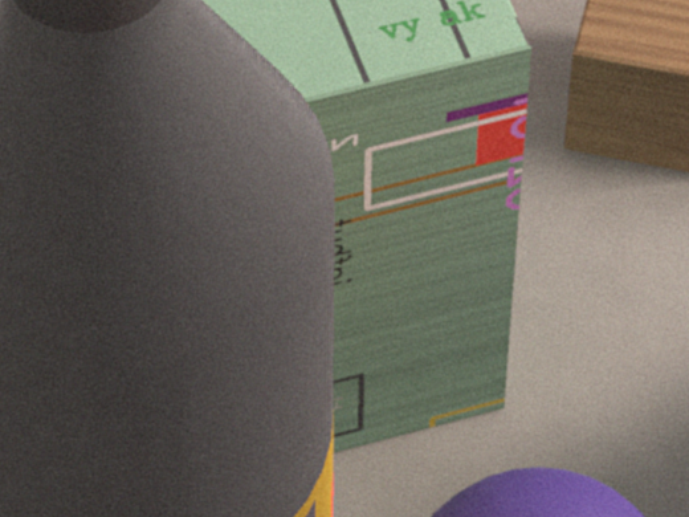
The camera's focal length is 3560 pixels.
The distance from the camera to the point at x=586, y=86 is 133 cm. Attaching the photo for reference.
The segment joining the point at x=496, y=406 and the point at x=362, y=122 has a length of 19 cm.
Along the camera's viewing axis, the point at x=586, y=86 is 133 cm out.
